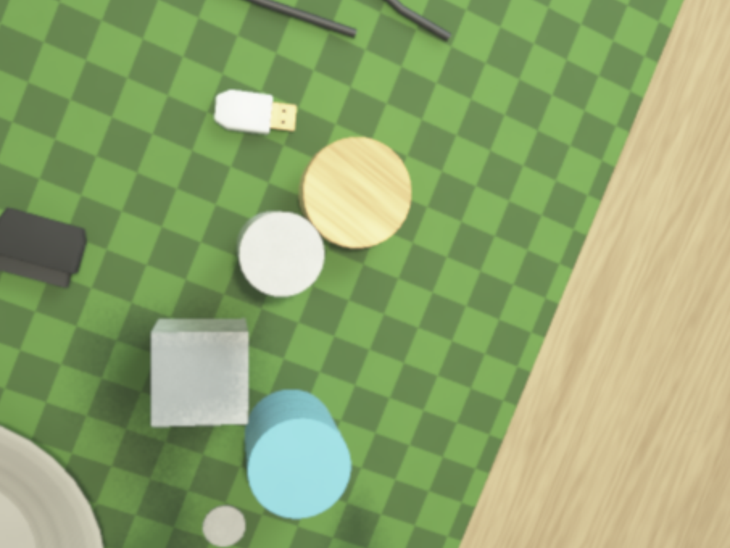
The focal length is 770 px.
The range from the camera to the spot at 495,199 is 40.2 centimeters.
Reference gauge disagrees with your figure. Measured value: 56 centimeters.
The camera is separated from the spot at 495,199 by 56 centimeters.
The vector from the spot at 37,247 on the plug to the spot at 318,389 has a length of 20.9 centimeters.
